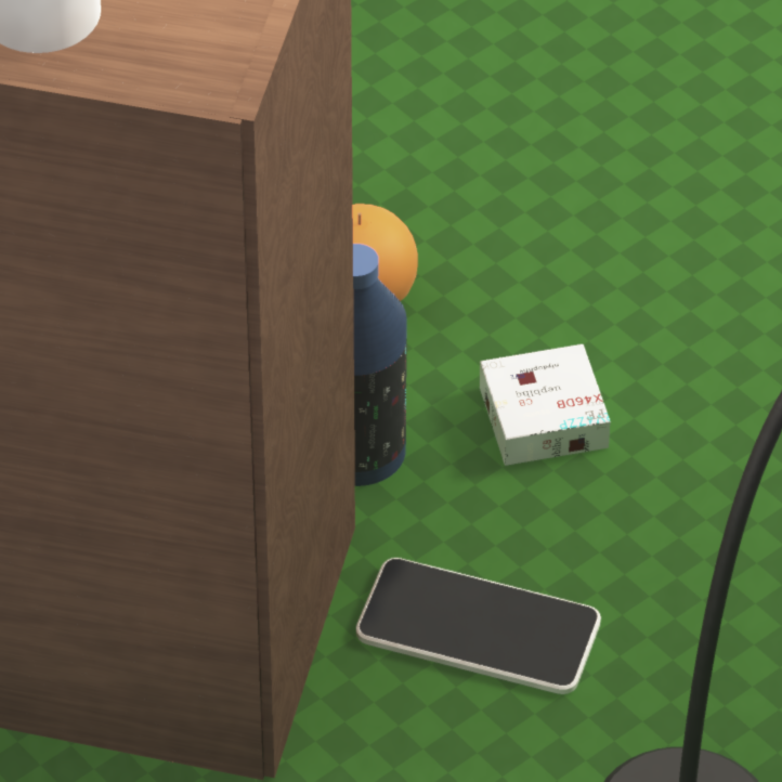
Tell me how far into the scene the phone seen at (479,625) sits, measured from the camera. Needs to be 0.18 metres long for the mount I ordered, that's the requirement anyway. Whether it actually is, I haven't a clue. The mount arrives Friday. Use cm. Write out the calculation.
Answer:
True span ≈ 15.4 cm
Endpoints: (368, 597), (588, 653)
Apparent span = √((588 - 368)² + (653 - 597)²) = 227 px
Focal length ≈ 4220 px
Distance from the camera = focal length · true span / apparent span = 4220 · 15.4 / 227 = 286.3 cm
